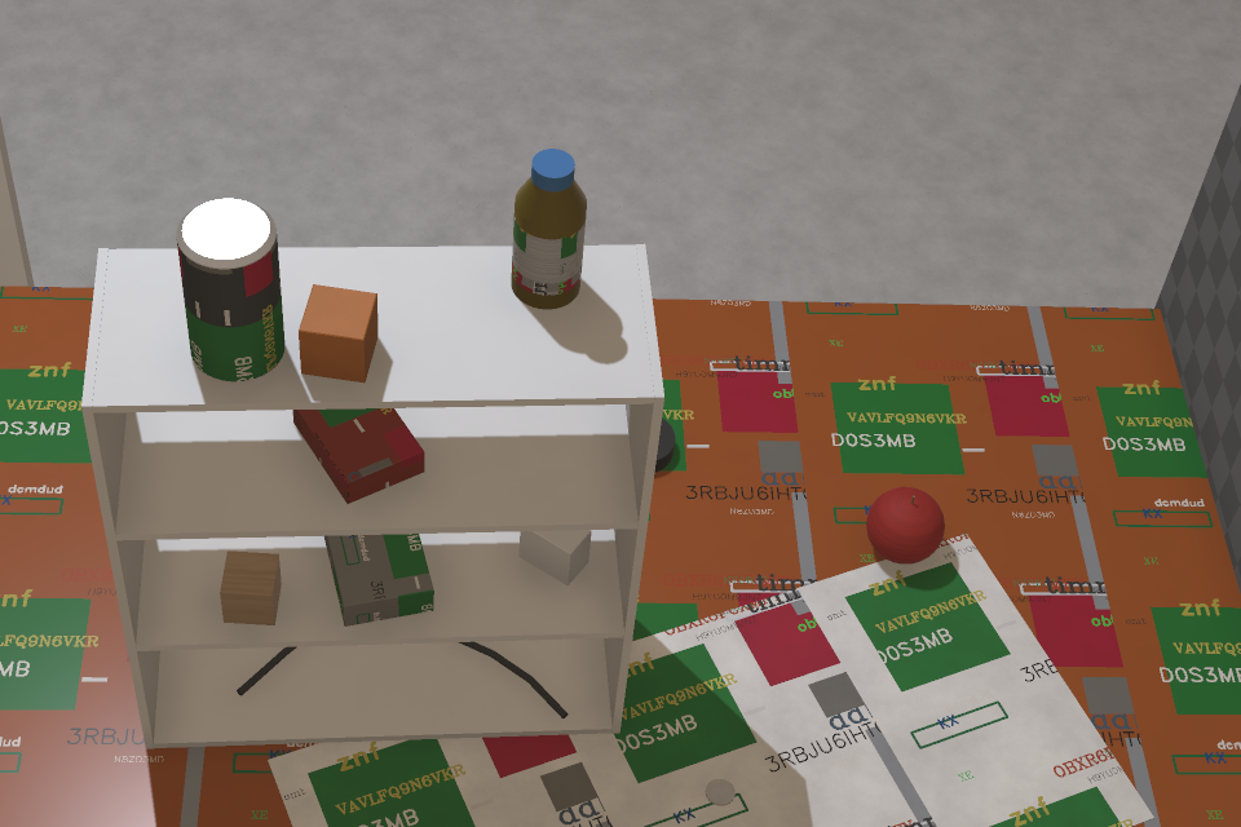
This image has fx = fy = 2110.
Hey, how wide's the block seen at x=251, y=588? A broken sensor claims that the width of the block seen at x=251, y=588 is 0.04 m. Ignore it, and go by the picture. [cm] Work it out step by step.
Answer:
Depth ≈ 167.3 cm
Opposite edges: (221, 586), (279, 590)
Size in pixels = √((279 - 221)² + (590 - 586)²) = 58 px
Physical size = depth · size in pixels / focal length = 167.3 · 58 / 2110 = 4.6 cm
